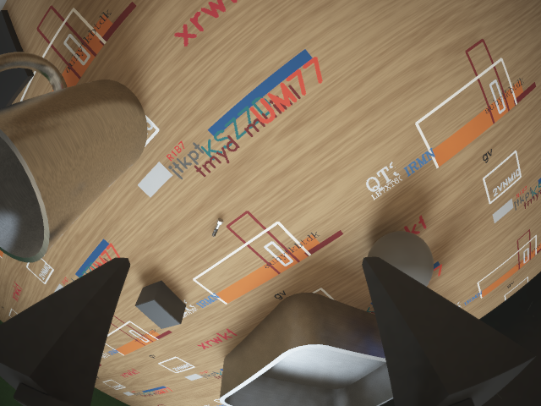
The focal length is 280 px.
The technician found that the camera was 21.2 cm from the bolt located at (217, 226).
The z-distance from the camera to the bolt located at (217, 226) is 21.2 cm.
